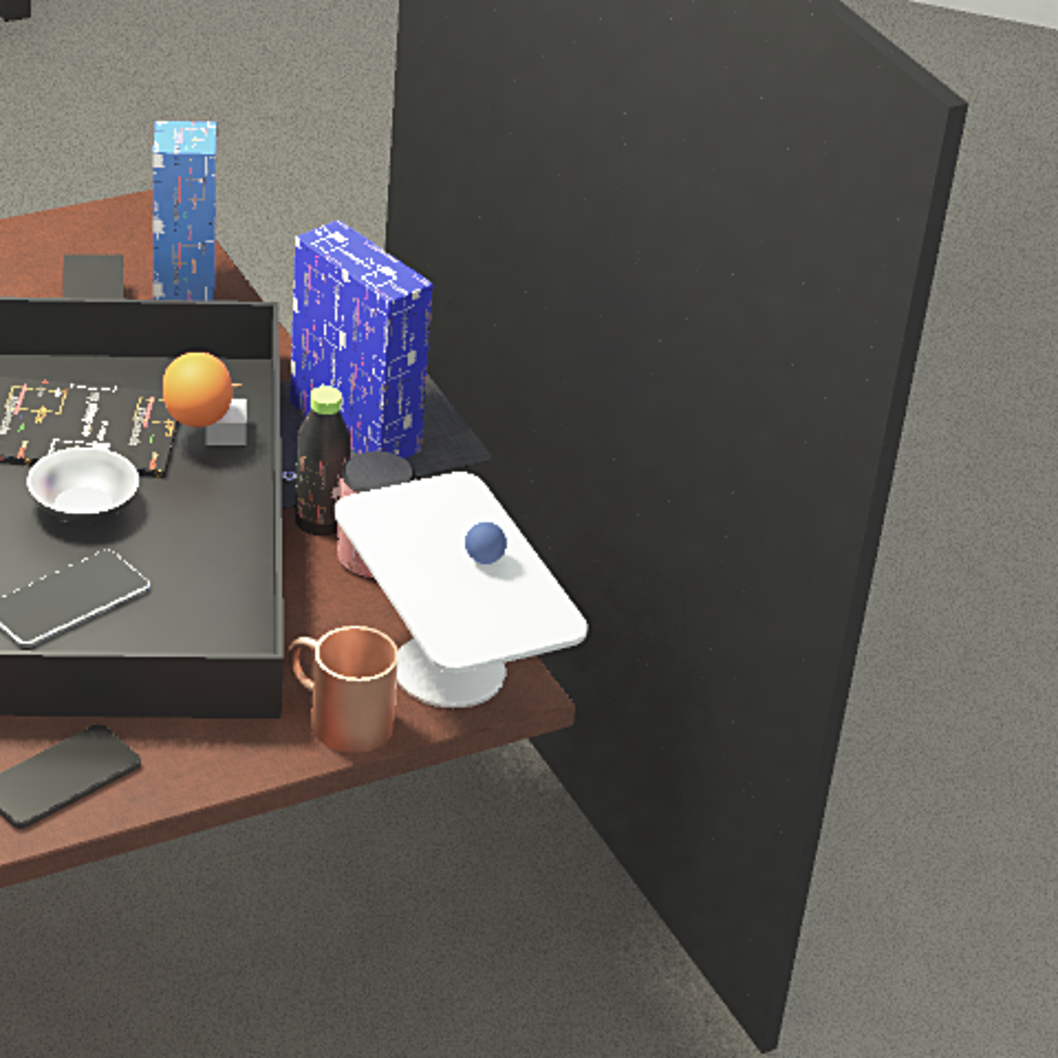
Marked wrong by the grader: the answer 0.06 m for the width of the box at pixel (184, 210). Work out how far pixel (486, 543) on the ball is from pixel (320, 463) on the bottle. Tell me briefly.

Straight line: 0.27 m.

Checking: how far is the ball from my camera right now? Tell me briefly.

The depth is 2.54 m.

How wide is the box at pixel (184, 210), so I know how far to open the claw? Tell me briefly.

About 0.07 m.

